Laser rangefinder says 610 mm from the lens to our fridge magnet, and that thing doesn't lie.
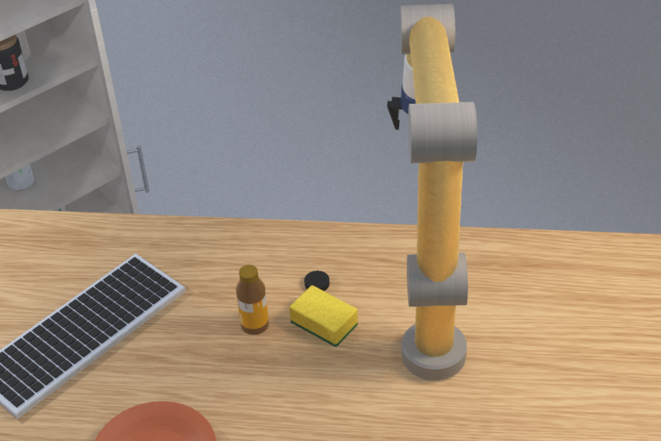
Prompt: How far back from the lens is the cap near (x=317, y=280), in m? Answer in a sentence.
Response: I'd estimate 1.93 m.

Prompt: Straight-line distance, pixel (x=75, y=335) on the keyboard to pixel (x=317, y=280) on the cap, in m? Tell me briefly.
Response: Somewhere around 0.42 m.

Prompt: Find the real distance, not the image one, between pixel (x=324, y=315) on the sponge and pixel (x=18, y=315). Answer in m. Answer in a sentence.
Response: That's roughly 0.53 m.

